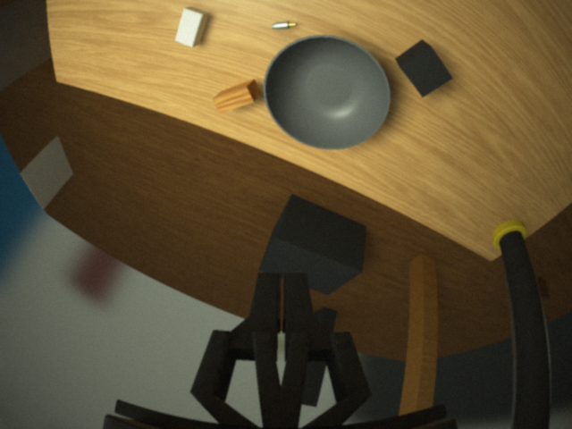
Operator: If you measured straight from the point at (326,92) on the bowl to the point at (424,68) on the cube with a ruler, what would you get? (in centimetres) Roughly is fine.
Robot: 15
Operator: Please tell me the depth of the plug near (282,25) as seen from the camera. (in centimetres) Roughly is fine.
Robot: 26
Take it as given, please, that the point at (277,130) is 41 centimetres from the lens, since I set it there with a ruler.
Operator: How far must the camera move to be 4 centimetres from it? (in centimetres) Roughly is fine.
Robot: 37
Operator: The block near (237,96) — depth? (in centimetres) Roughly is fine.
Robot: 34
